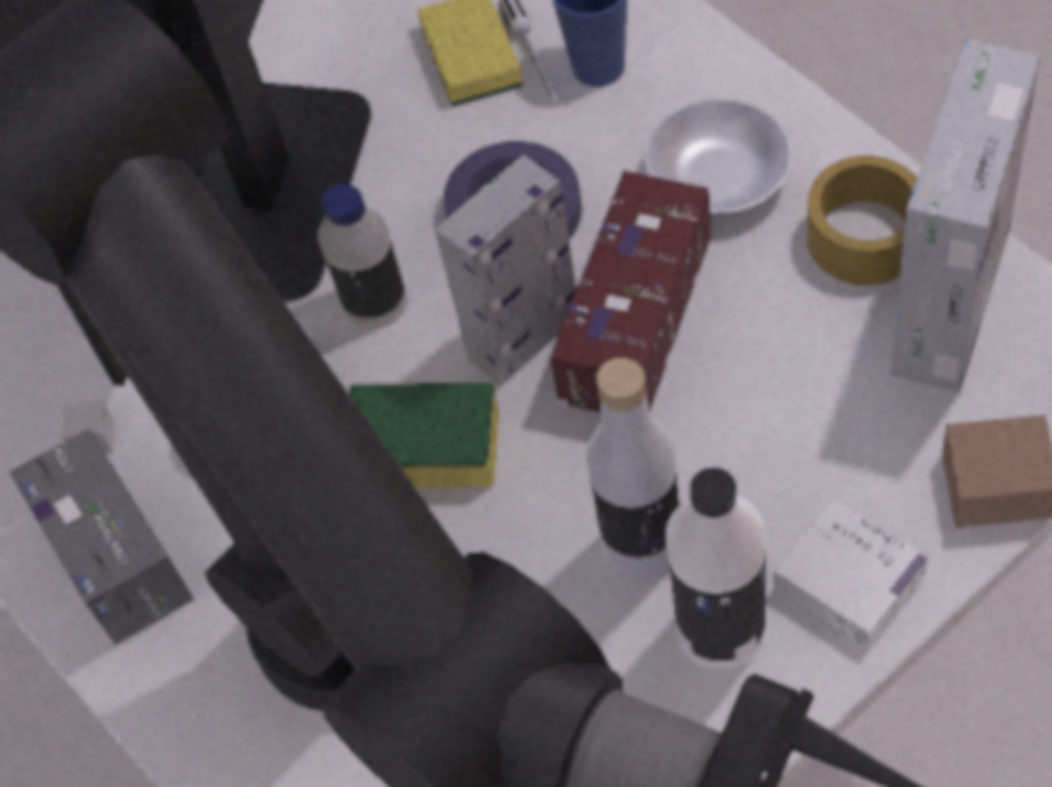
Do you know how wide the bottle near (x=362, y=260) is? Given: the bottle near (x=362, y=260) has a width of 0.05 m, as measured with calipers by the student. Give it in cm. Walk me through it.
True size ≈ 5.0 cm (from the question)
Answer: 5.0 cm
